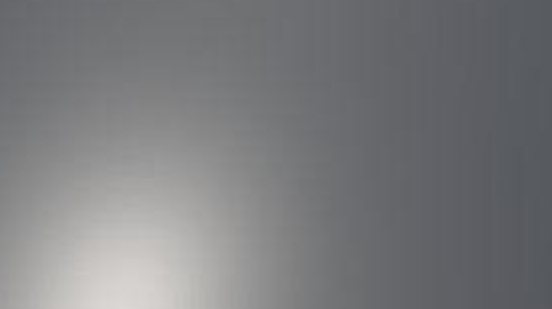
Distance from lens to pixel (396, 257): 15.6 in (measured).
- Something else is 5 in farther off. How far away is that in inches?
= 20.6
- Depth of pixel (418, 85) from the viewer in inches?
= 13.8
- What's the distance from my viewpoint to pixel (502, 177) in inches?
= 14.7
